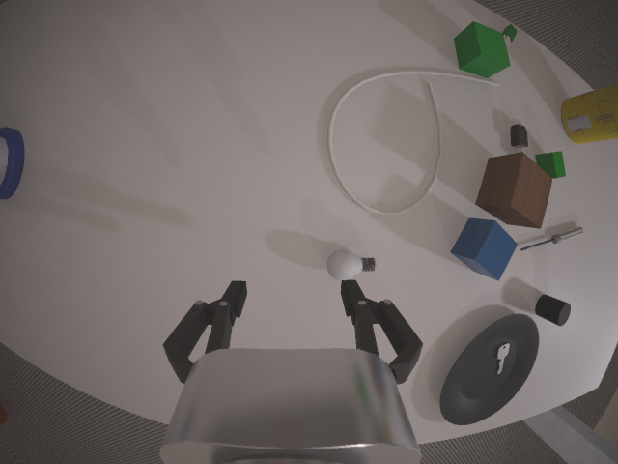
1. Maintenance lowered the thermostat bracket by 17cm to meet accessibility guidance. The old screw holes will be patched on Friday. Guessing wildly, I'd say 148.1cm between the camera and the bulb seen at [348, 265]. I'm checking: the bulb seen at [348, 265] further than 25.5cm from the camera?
nope
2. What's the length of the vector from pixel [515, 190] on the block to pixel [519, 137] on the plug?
~8.9cm
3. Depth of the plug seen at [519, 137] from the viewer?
~22.4cm
